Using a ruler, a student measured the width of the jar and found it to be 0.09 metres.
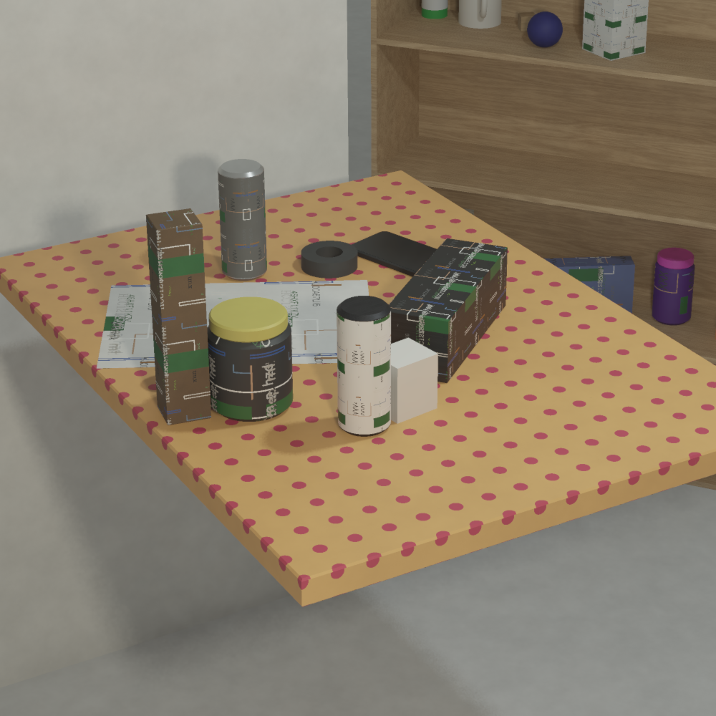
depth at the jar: 2.1 metres
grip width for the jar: 0.09 metres
